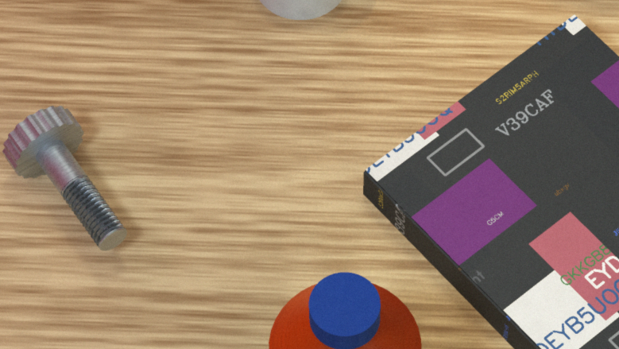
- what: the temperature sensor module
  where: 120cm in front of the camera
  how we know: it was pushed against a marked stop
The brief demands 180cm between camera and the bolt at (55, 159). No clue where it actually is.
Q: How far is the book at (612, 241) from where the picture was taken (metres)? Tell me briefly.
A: 1.25 m, roughly.
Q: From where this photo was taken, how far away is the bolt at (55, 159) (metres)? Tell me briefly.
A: About 1.27 m from the camera.
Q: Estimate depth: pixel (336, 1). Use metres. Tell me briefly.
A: 1.34 m.
